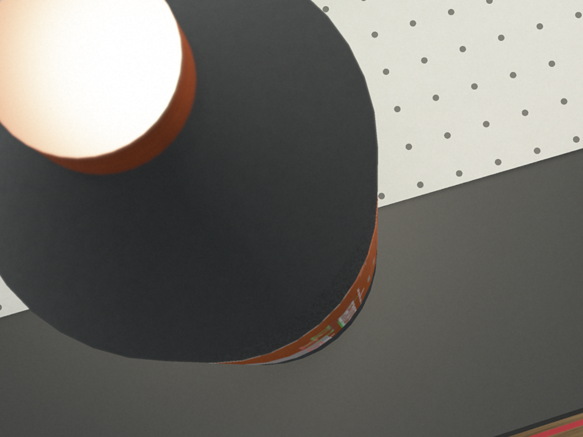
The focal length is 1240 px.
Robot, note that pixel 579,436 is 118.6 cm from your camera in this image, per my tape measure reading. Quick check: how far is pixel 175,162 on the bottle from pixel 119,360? Roughly 27 cm
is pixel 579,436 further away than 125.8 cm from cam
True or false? False
